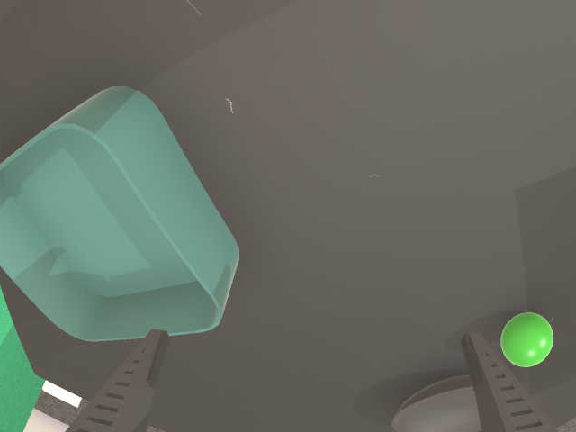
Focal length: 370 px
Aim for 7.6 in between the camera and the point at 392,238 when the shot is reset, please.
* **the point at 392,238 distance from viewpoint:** 8.3 in
